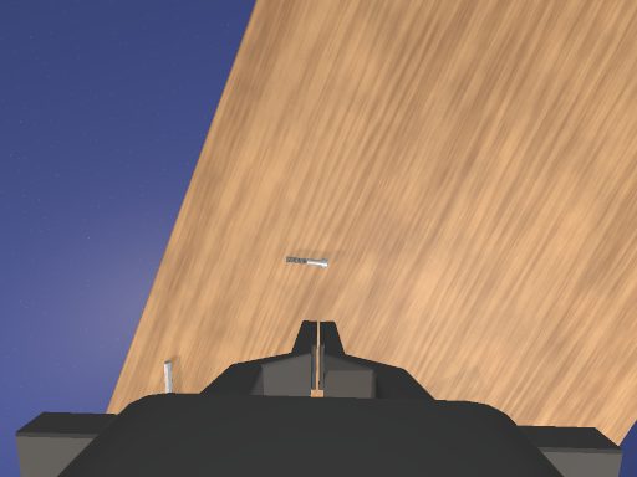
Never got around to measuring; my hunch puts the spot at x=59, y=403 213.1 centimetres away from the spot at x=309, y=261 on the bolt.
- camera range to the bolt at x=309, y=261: 24.4 centimetres
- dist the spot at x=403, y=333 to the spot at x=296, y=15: 31.6 centimetres
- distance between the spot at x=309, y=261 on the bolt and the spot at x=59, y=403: 190.5 centimetres
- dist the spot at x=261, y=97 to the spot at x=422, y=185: 17.1 centimetres
